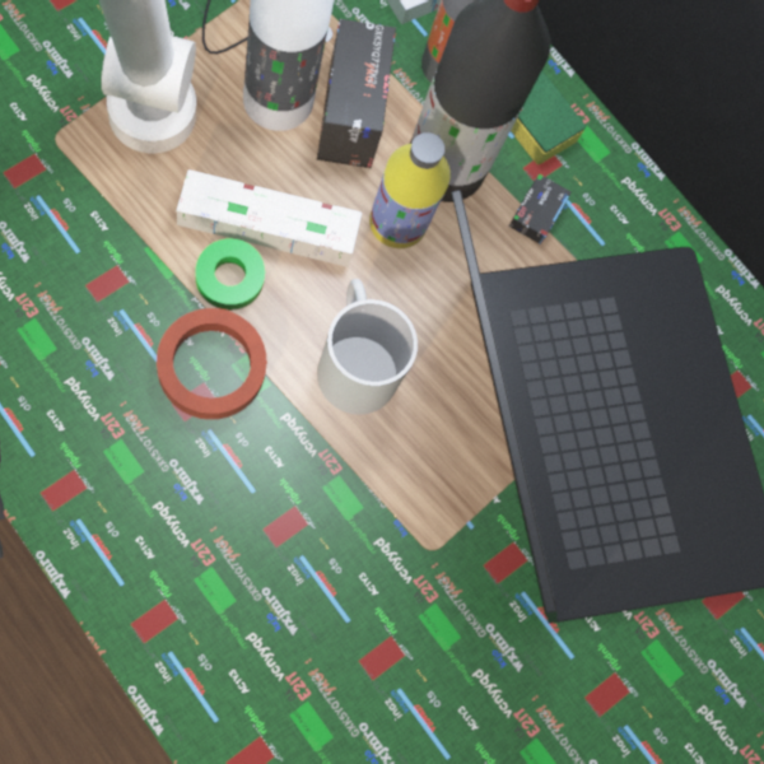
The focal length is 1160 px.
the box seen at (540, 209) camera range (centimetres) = 120.3
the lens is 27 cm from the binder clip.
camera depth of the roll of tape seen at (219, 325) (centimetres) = 114.4
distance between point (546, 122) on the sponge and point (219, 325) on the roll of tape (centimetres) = 41
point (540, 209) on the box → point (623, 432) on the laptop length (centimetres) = 24.4
